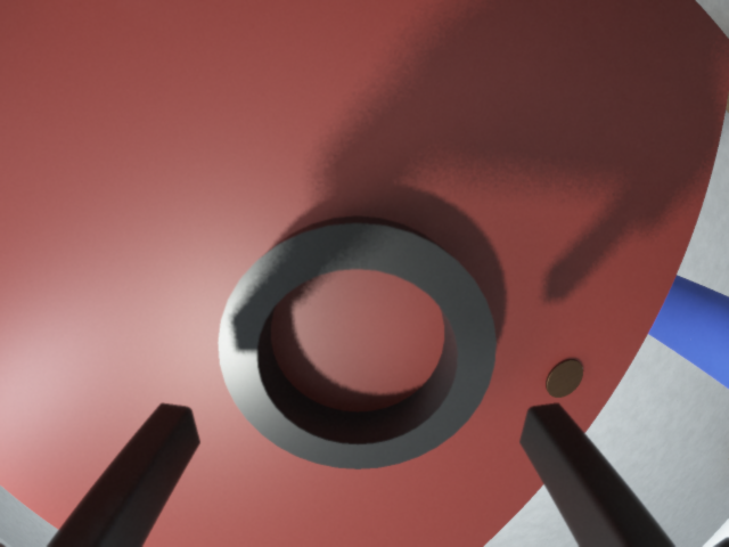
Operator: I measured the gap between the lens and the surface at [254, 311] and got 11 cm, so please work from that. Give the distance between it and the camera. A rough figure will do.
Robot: 11 cm
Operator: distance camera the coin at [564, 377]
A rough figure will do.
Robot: 14 cm
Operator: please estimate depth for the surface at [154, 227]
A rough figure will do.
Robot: 12 cm
